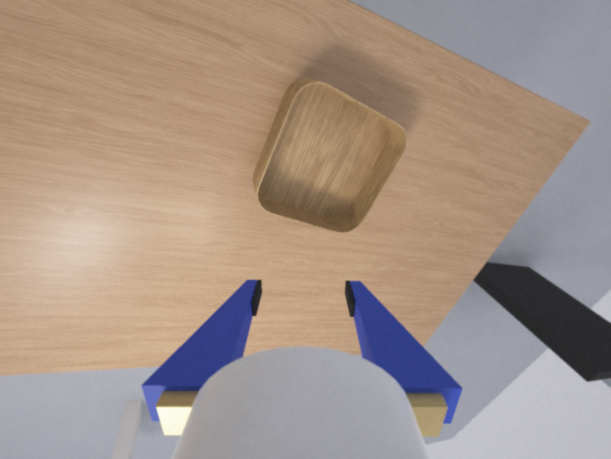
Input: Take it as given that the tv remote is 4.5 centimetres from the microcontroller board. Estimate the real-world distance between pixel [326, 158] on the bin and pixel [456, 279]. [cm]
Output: ~53.1 centimetres
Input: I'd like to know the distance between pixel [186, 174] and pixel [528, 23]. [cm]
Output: About 183.6 centimetres.
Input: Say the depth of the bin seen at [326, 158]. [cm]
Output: Roughly 45.2 centimetres from the viewpoint.
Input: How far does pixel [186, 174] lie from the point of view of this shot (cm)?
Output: Its depth is about 41 centimetres.
